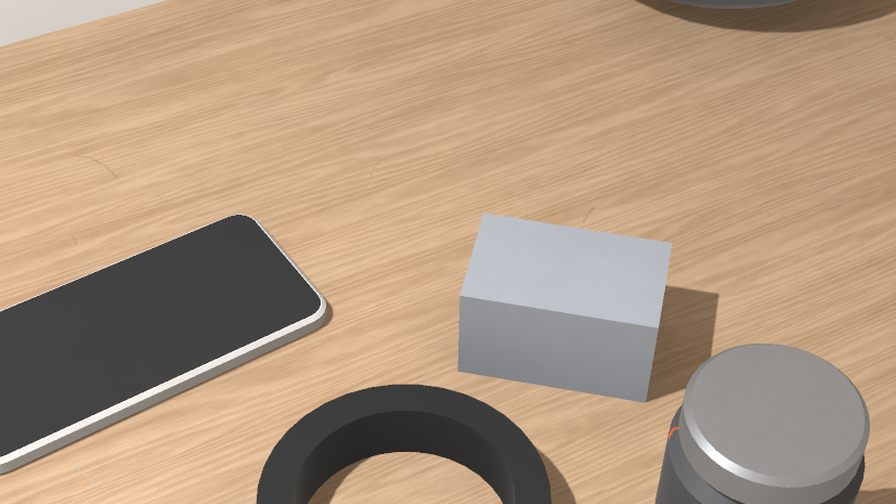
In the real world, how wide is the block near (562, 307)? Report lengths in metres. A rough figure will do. around 0.07 meters
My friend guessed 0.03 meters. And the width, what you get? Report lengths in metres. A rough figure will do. around 0.07 meters
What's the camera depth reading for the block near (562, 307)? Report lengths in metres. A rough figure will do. around 0.56 meters
